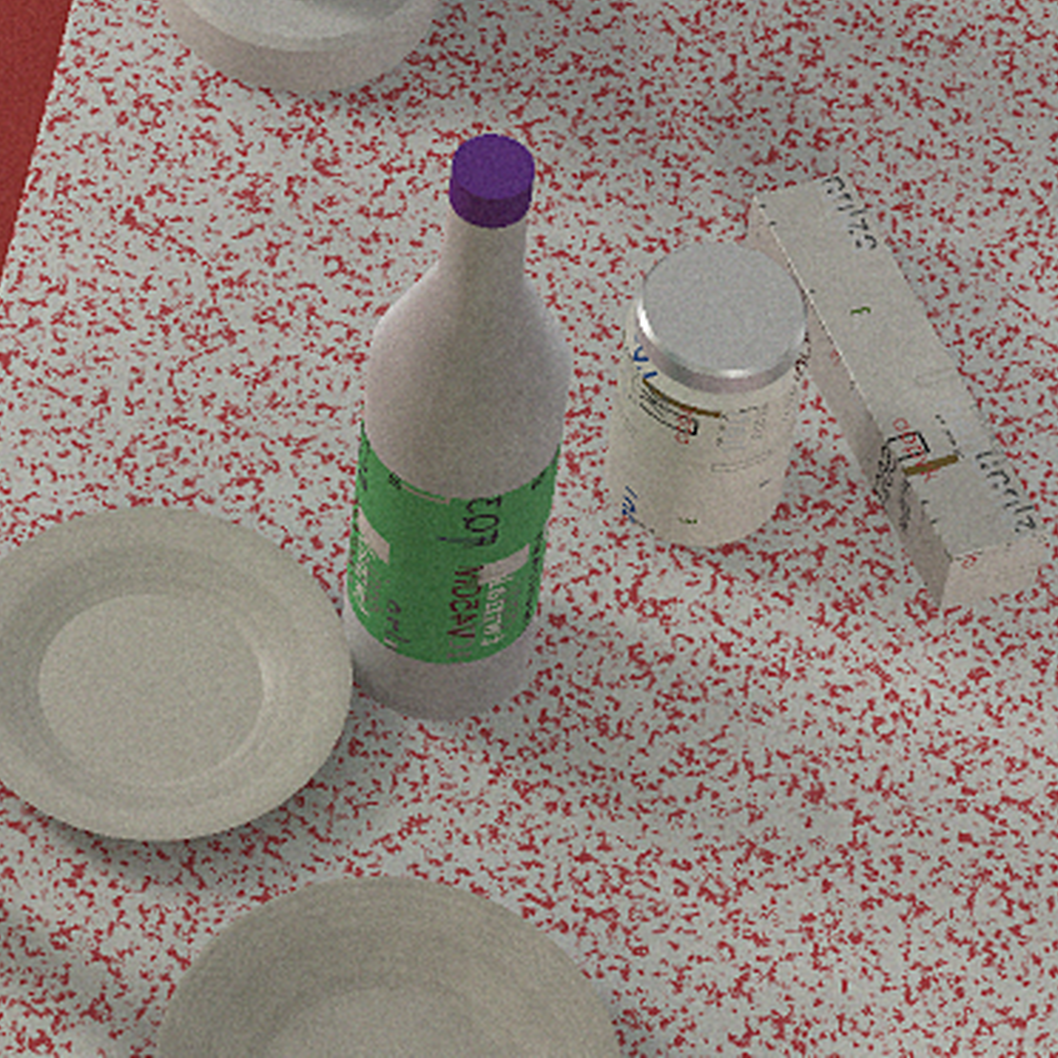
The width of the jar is 0.07 m.
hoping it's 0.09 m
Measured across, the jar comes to 0.07 m.
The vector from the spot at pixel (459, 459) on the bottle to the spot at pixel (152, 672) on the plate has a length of 0.2 m.
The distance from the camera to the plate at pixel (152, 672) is 2.26 m.
